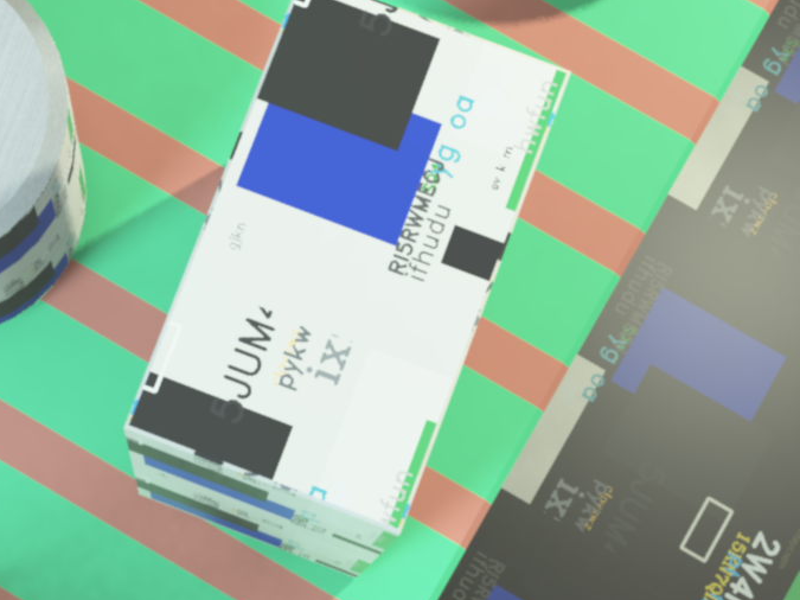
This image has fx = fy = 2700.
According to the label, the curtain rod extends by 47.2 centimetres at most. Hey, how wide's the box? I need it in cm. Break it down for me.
Distance ≈ 55.2 cm
Edges: (201, 227), (475, 329)
Apparent span = sqrt((475 - 201)^2 + (329 - 227)^2) = 292 px
Physical span = distance * apparent span / focal length = 55.2 * 292 / 2700 = 6.0 cm
